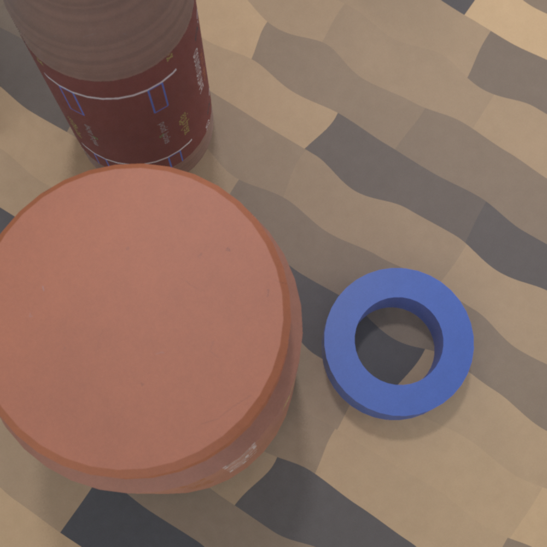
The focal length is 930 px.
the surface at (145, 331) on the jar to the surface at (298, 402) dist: 12.4 cm
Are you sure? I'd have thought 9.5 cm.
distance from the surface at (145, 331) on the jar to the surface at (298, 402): 12.4 cm
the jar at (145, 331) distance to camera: 23.8 cm
